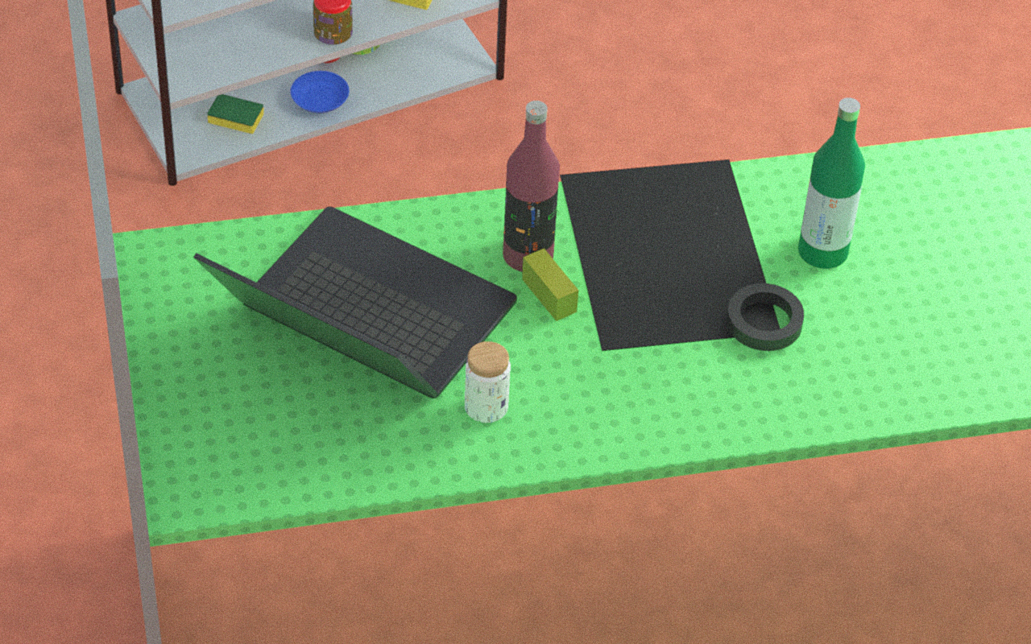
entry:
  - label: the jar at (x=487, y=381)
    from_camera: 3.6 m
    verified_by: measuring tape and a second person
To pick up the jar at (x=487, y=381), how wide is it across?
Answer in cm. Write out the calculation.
Distance ≈ 360.0 cm (as stated)
Opposite edges: (466, 381), (508, 382)
Size in the image = √((508 − 466)² + (382 − 381)²) = 42 px
Focal length ≈ 2610 px
Real size = distance × size in the image / focal length = 360.0 × 42 / 2610 = 5.8 cm
